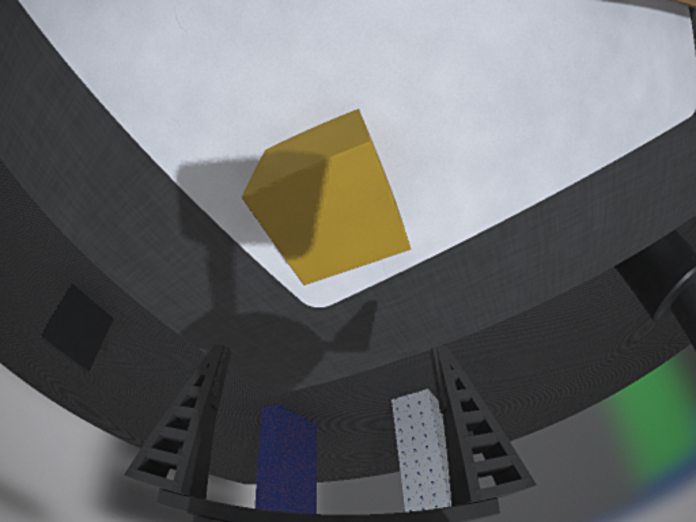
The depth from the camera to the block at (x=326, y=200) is 91 mm.
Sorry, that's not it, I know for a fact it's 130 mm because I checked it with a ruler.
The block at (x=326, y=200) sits 130 mm from the camera.
